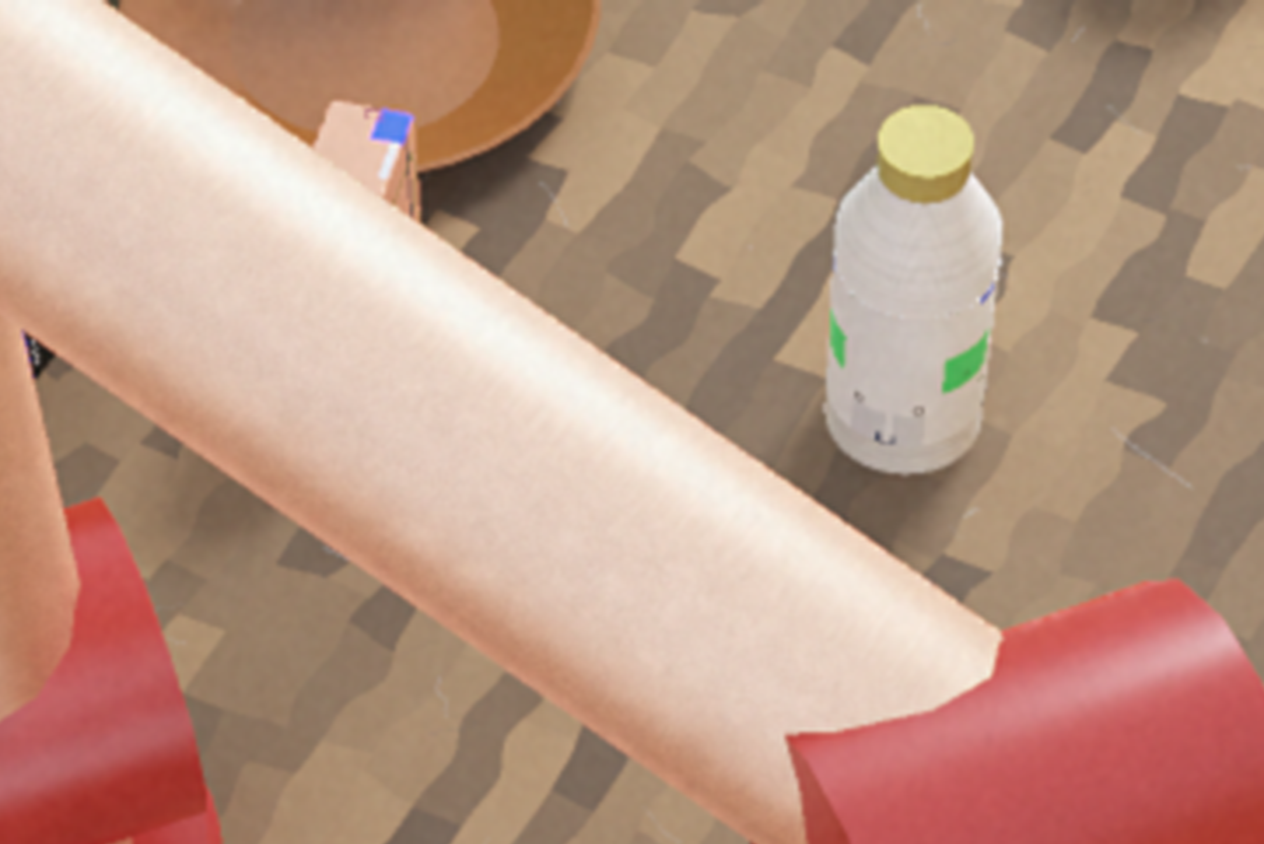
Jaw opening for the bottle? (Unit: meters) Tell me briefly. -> 0.05 m
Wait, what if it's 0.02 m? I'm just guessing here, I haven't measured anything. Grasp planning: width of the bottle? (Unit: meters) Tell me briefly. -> It's about 0.05 m across.
